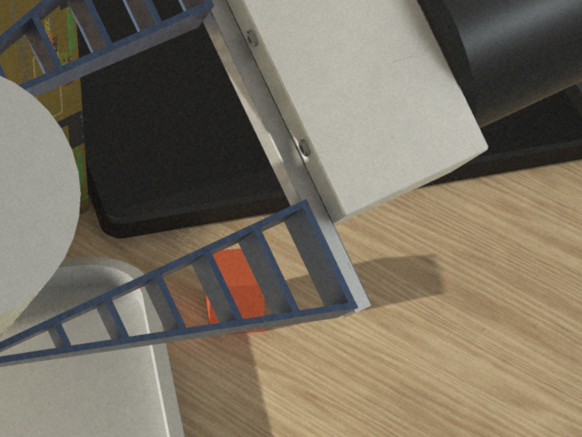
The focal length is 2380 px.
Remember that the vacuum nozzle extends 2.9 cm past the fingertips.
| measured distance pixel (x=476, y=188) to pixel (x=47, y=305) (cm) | 21.3 |
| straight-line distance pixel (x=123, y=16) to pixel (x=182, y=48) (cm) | 4.2 |
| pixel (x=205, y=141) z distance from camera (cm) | 112 |
